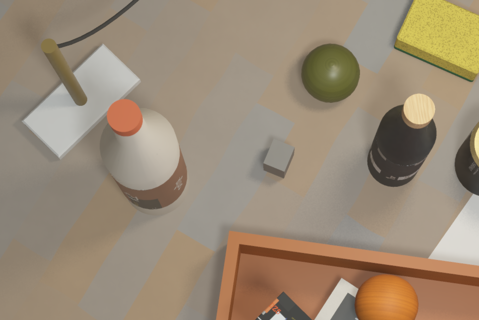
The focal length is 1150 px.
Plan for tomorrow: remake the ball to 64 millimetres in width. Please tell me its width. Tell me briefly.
Width-wise, the ball comes in at 65 millimetres.

